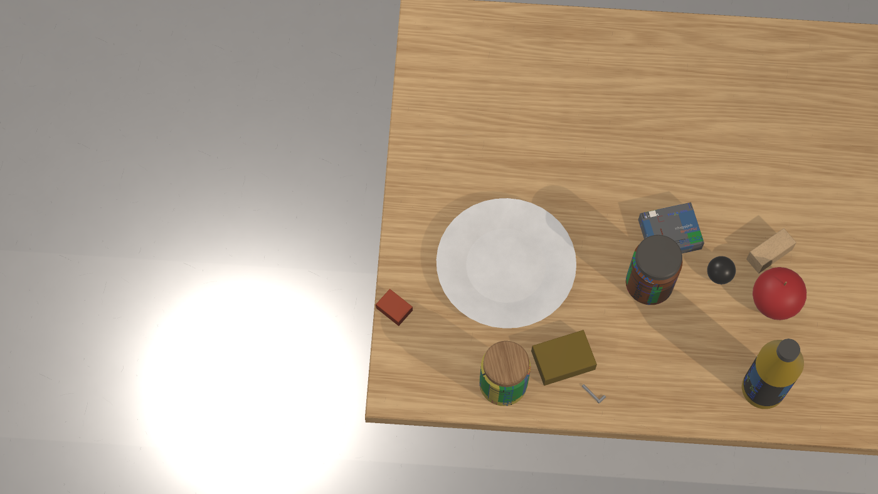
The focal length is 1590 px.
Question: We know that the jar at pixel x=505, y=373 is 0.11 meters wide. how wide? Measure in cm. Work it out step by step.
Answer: True span ≈ 11.0 cm (your figure)
There's nothing to calculate: the width is 11.0 cm.
